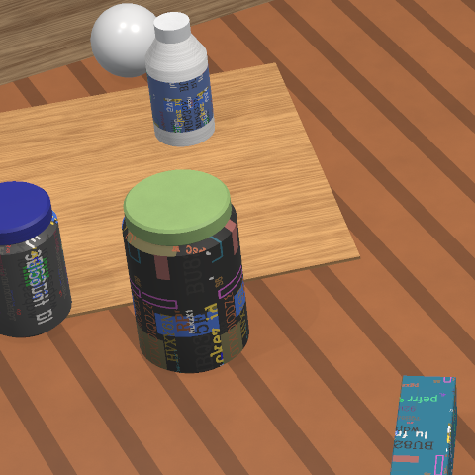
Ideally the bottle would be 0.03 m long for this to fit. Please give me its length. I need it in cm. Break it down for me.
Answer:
Distance from the camera ≈ 169.5 cm
Opposite edges: (170, 12), (187, 145)
Apparent size = sqrt((187 - 170)^2 + (145 - 12)^2) = 134 px
Focal length ≈ 1990 px
Actual size = distance from the camera * apparent size / focal length = 169.5 * 134 / 1990 = 11.4 cm
